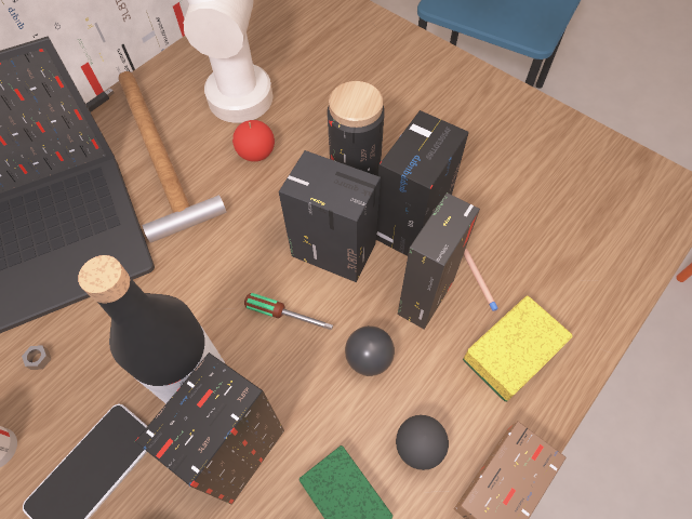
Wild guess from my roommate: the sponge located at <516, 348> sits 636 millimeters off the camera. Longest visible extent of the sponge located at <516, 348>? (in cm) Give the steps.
Distance from the camera ~ 64.1 cm
Edge pixels: (483, 380), (548, 314)
Size in the image = sqrt((548 - 483)**2 + (380 - 314)**2) = 93 px
Focal length ~ 540 px
Physical size = distance from the camera * size in the image / focal length = 64.1 * 93 / 540 = 11.0 cm
